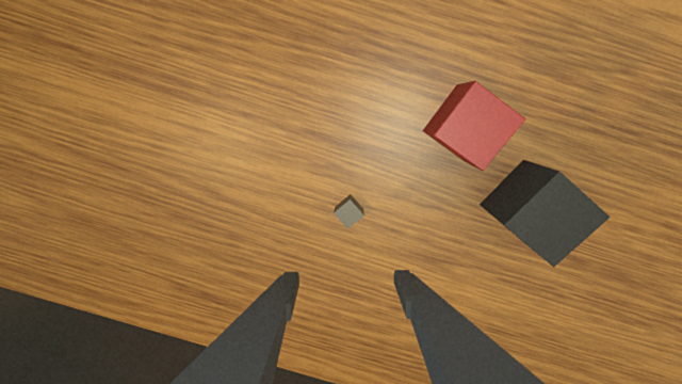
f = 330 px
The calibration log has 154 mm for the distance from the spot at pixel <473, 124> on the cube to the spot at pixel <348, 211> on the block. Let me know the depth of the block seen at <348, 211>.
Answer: In camera coordinates, the block seen at <348, 211> has a depth of 366 mm.
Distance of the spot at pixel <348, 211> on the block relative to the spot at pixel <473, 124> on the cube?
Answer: The spot at pixel <473, 124> on the cube and the spot at pixel <348, 211> on the block are 154 mm apart.
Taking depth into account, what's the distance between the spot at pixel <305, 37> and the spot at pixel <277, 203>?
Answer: The Euclidean distance from the spot at pixel <305, 37> to the spot at pixel <277, 203> measures 185 mm.
